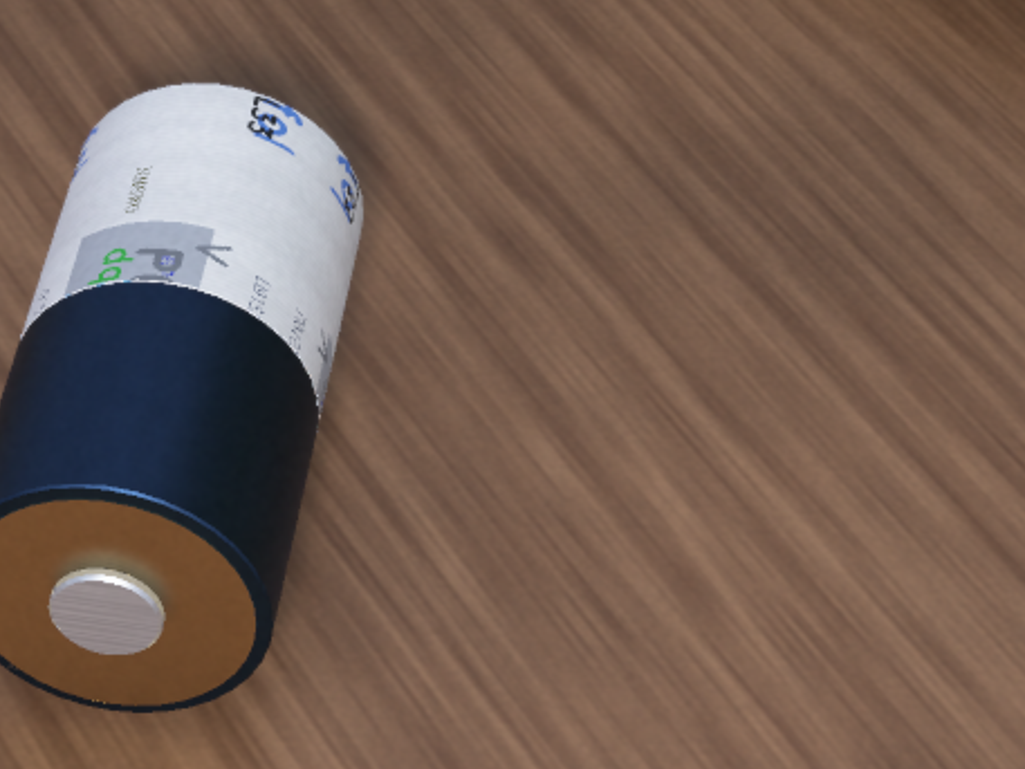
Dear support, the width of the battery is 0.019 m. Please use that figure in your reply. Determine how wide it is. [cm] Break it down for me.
Physical size = 1.9 cm (from the question)
There's nothing to calculate: the width is 1.9 cm.
